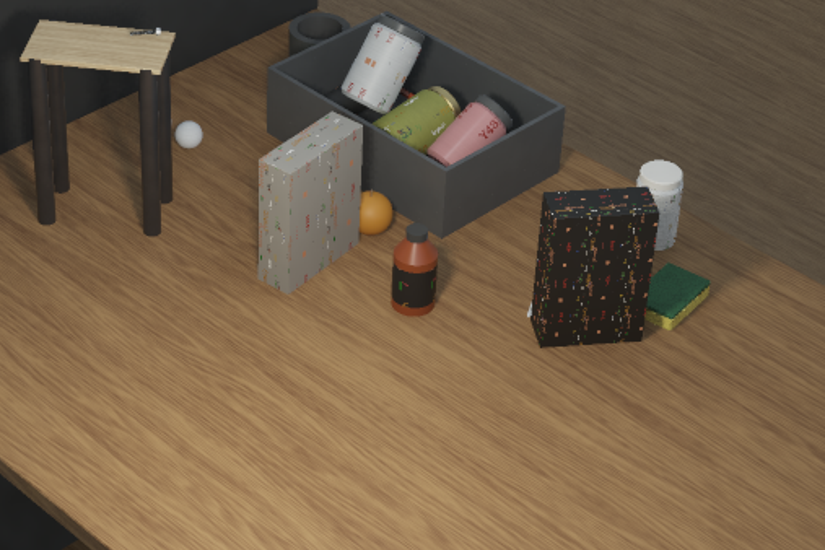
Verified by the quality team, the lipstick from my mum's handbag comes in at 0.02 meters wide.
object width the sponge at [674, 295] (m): 0.07
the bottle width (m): 0.06
